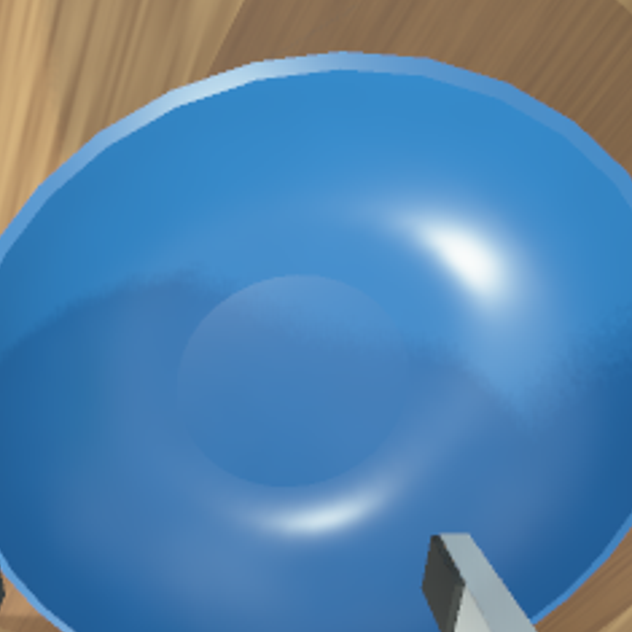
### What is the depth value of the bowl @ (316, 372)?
22.6 cm

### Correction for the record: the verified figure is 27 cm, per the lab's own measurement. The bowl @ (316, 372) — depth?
27 cm

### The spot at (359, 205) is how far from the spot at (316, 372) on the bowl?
6.7 cm

